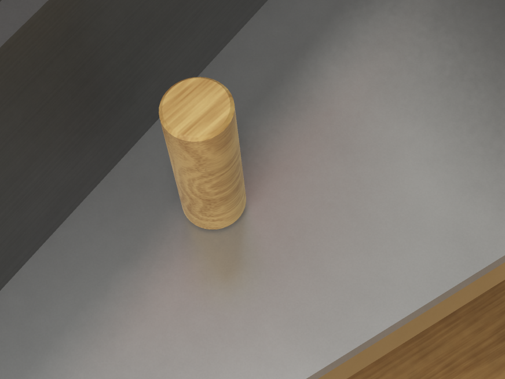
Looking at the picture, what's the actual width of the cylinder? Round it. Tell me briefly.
About 3 cm across.
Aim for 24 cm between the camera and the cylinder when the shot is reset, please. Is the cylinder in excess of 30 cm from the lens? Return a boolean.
True
